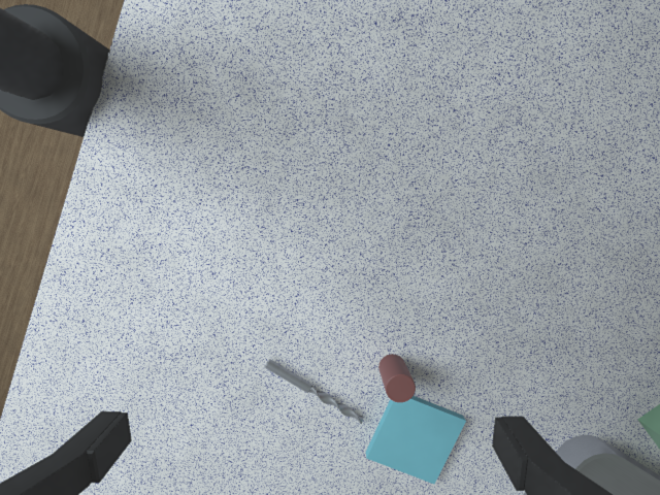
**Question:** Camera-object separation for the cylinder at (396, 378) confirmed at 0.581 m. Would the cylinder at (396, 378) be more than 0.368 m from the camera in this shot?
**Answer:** Yes.

